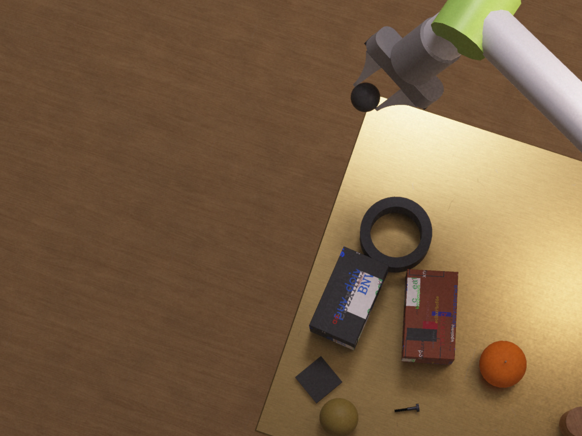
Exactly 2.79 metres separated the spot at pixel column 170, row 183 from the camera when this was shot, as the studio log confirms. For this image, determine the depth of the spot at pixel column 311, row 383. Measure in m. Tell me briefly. Depth: 1.9 metres.
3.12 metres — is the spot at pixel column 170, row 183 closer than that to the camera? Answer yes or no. Yes
